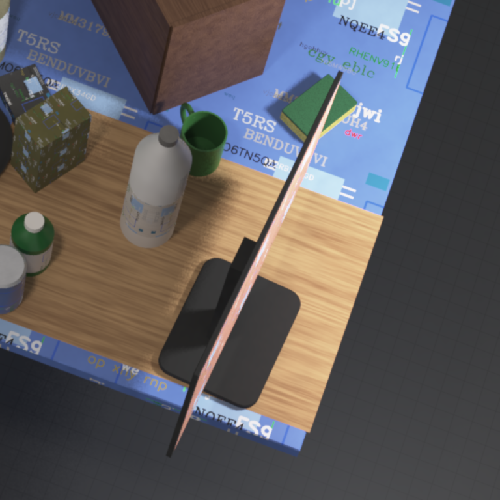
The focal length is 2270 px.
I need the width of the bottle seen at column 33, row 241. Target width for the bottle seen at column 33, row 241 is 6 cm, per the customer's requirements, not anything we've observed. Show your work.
Depth ≈ 351.0 cm
Edge pixels: (10, 241), (52, 247)
Span in the image = √((52 - 10)² + (247 - 241)²) = 42 px
Actual span = depth × span in the image / focal length = 351.0 × 42 / 2270 = 6.5 cm
